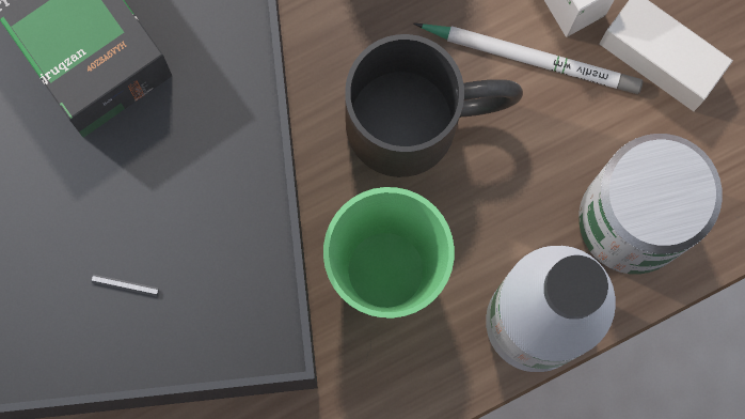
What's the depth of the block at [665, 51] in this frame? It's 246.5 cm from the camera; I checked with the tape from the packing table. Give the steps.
Depth ≈ 246.5 cm, as given
Answer: 246.5 cm
